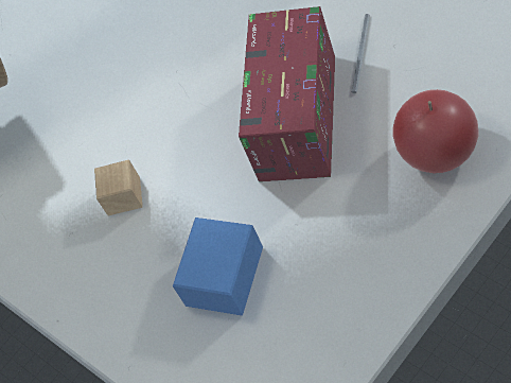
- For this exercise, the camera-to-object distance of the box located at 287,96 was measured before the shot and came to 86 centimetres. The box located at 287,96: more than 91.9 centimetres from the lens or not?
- No.
